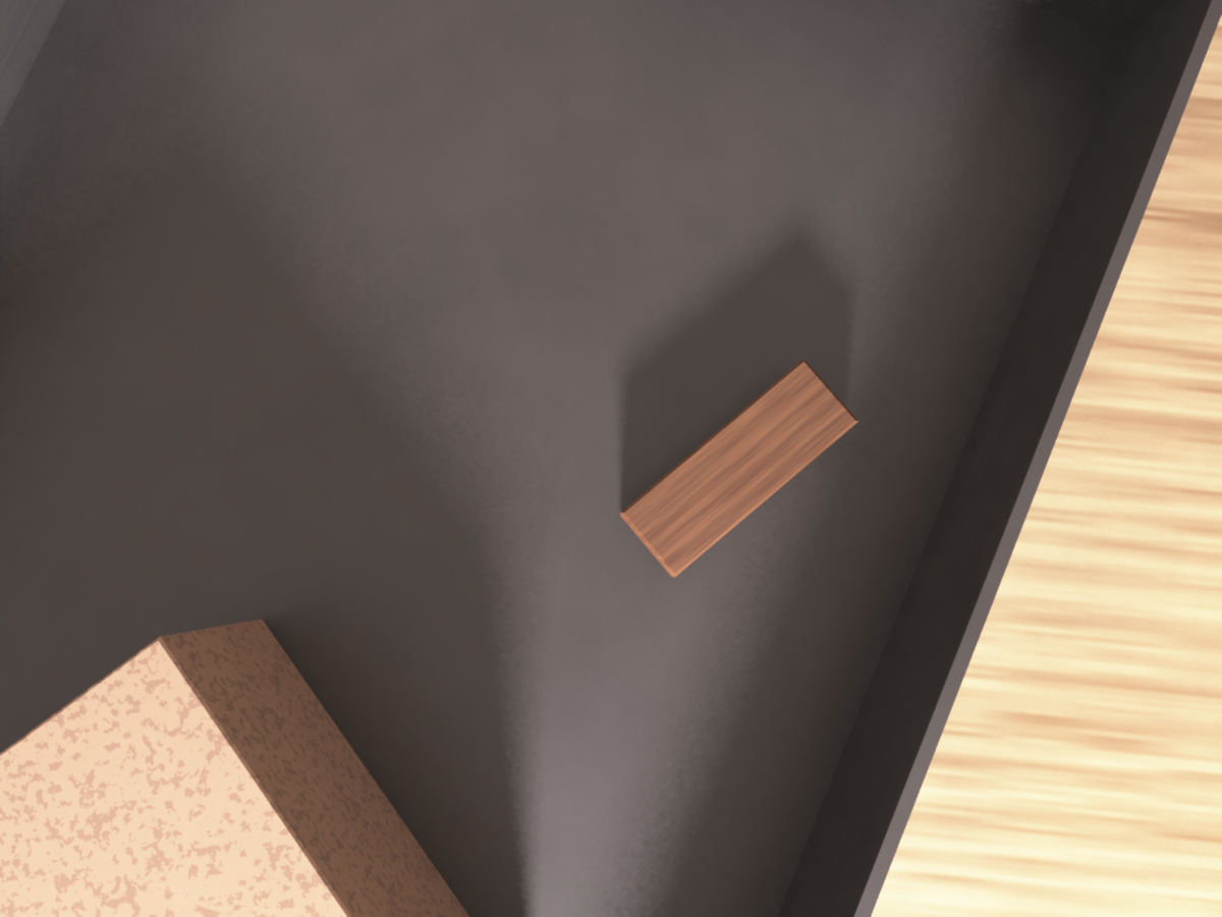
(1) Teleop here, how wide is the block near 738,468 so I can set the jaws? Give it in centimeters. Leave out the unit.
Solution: 2.9
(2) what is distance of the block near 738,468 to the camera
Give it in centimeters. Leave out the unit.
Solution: 34
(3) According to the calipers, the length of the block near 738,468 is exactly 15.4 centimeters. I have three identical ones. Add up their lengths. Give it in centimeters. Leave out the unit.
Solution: 46.2
